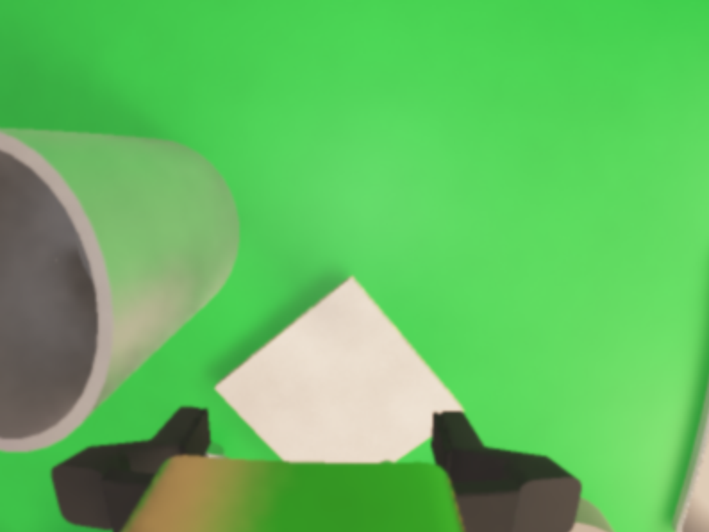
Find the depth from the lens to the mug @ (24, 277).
15.1 cm
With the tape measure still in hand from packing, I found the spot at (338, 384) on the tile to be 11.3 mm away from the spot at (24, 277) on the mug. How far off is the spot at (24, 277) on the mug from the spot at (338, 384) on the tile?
Roughly 11.3 cm. The 11.3 mm figure must have the wrong number or unit.
